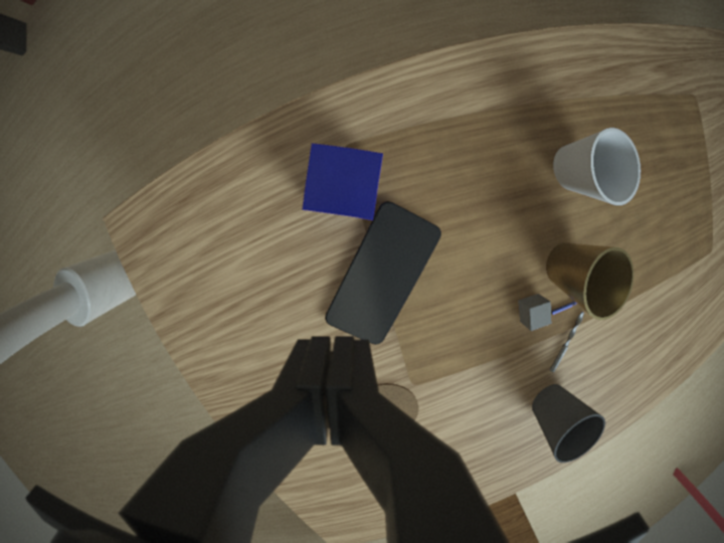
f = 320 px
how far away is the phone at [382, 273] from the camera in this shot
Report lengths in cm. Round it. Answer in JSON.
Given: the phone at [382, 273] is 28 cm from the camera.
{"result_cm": 28}
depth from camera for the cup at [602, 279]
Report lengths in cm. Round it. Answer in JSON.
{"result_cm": 25}
